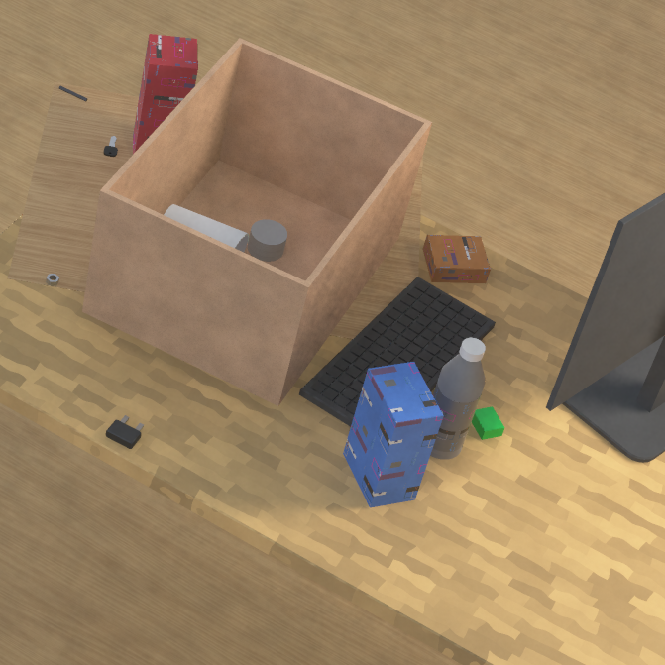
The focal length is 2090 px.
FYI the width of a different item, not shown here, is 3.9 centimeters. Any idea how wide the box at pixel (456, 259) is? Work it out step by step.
Distance from the camera ≈ 296.5 cm
Endpoints: (425, 259), (487, 259)
Size in the image = 487 - 425 = 62 px
Real size = distance from the camera × size in the image / focal length = 296.5 × 62 / 2090 = 8.8 cm
